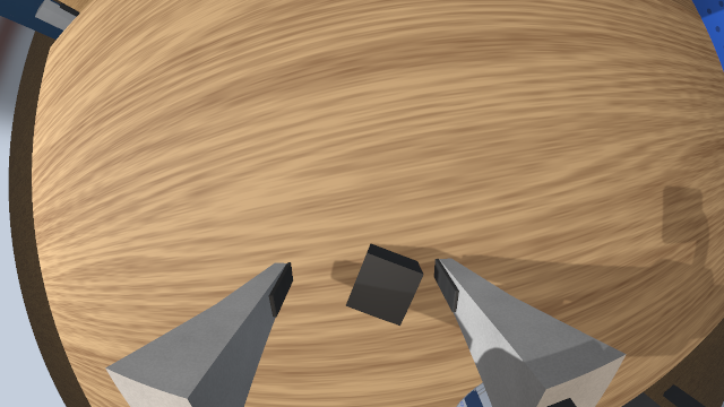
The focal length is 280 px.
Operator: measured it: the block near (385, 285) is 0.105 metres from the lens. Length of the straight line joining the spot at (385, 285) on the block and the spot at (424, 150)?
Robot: 0.063 metres
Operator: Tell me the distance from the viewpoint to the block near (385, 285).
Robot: 0.105 metres
